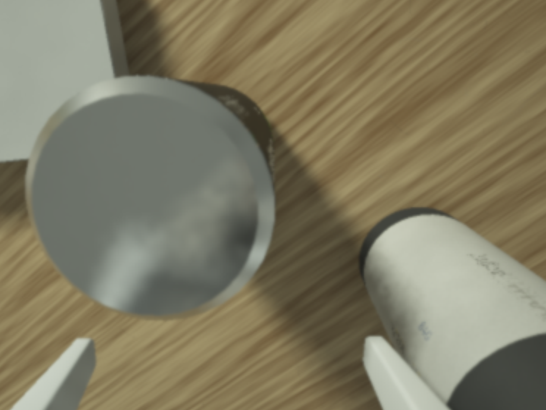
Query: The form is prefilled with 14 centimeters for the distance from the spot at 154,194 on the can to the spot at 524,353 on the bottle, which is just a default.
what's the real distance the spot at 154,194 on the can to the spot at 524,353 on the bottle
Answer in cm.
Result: approx. 10 centimeters
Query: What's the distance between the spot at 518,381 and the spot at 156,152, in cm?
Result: approx. 10 centimeters
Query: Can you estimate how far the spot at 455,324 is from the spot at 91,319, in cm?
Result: approx. 21 centimeters
